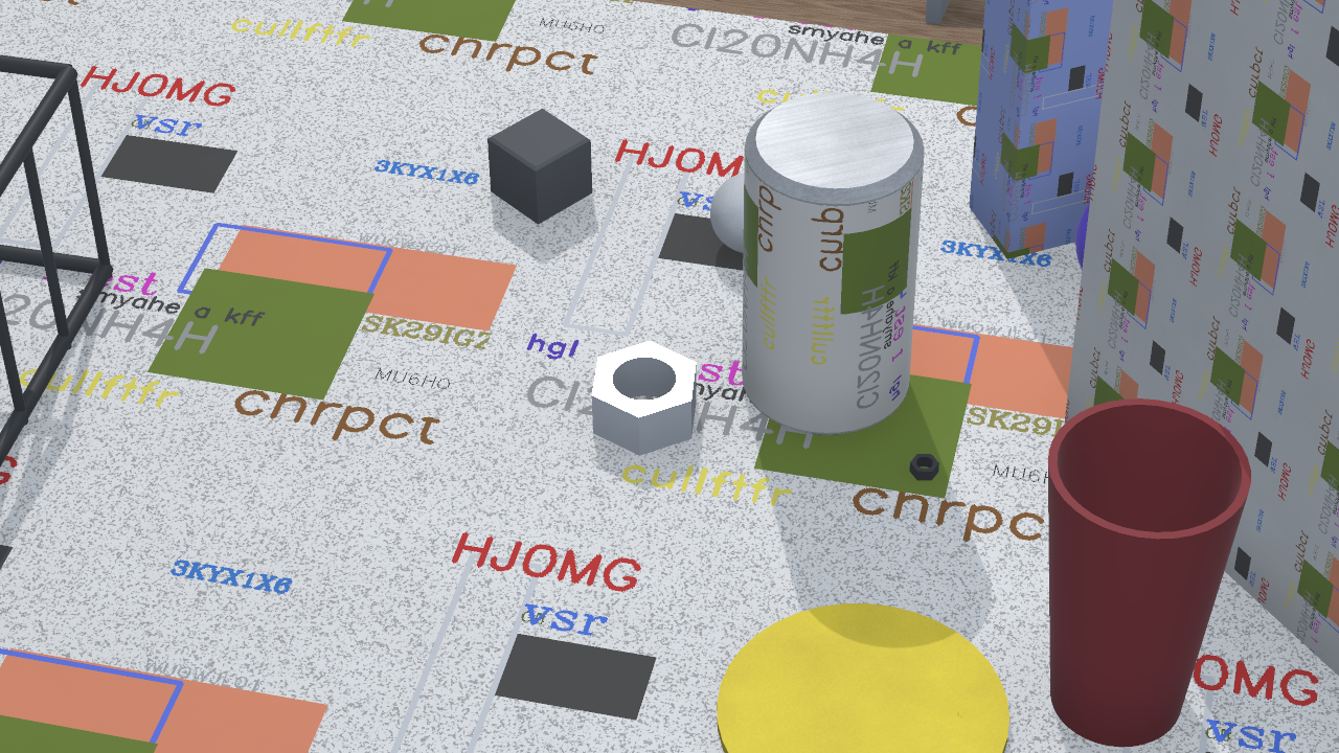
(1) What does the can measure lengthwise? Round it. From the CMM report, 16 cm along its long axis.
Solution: 16 cm
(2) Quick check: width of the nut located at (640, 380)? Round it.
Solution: About 5 cm
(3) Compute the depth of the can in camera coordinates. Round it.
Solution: About 126 cm
